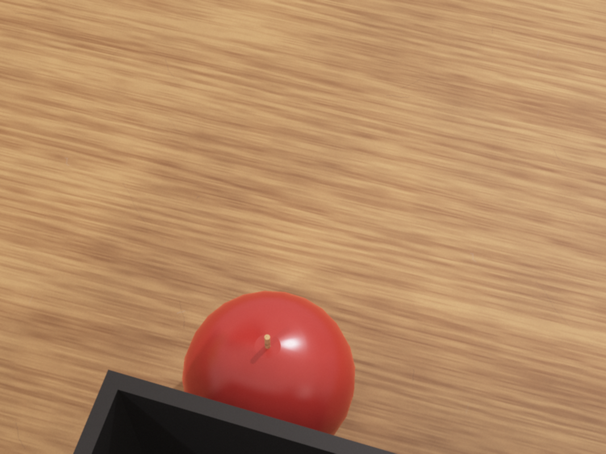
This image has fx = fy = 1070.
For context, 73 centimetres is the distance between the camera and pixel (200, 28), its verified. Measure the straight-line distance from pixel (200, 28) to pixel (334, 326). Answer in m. ~0.27 m.
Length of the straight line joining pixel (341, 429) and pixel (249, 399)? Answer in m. ~0.091 m.
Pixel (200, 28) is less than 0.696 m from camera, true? No.
